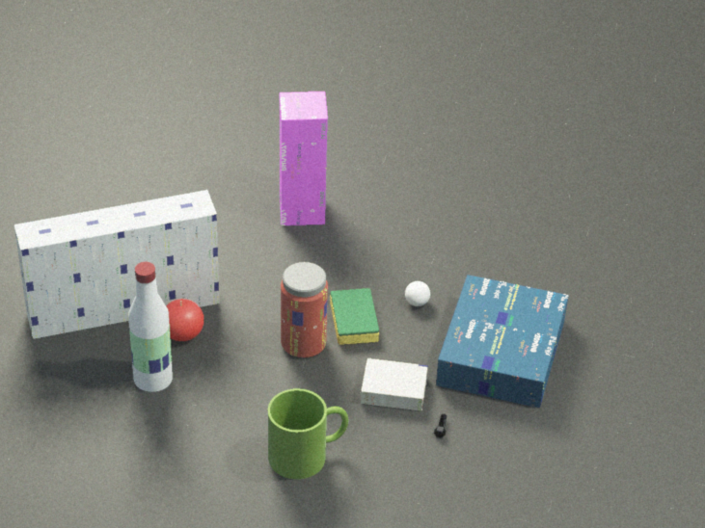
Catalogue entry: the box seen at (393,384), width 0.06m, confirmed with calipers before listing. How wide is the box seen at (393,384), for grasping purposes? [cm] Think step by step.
Real size = 6.0 cm (your figure)
Answer: 6.0 cm
